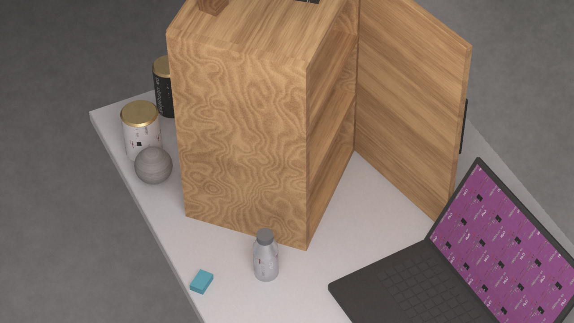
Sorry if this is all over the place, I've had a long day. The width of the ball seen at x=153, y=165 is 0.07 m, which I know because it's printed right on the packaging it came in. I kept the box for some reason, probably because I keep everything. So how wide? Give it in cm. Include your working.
Physical span = 7.0 cm, as given
No estimate is needed, so the answer is 7.0 cm.
